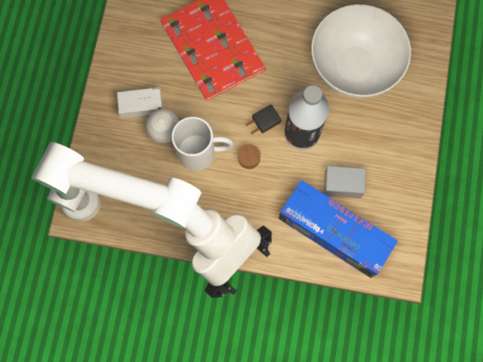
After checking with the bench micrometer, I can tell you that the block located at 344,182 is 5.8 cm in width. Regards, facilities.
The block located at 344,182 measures 5.8 cm across.
